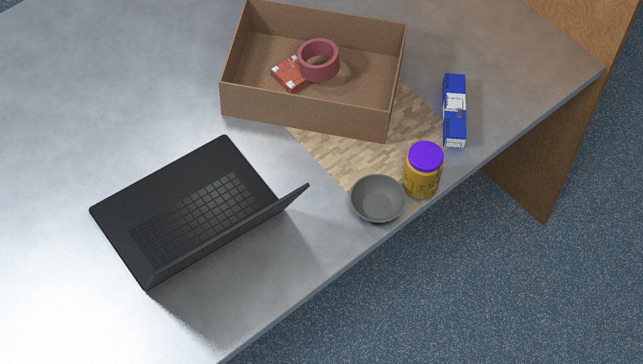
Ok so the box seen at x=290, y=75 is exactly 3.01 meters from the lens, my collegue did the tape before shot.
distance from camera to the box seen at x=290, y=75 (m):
3.01
